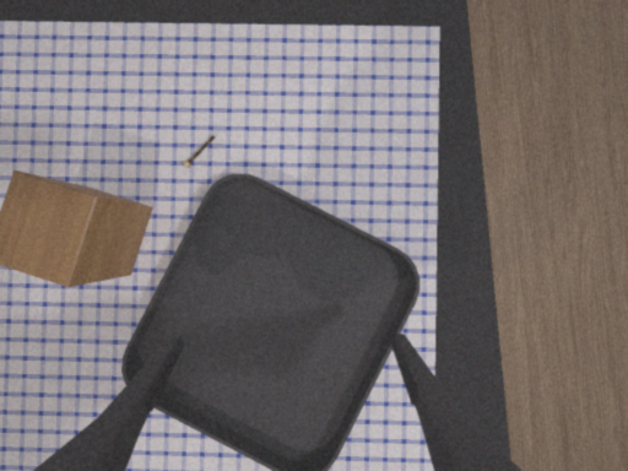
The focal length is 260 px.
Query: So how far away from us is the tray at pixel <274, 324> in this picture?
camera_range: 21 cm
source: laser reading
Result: 21 cm
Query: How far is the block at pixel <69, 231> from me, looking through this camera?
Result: 15.9 cm
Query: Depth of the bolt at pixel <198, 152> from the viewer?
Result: 21.2 cm
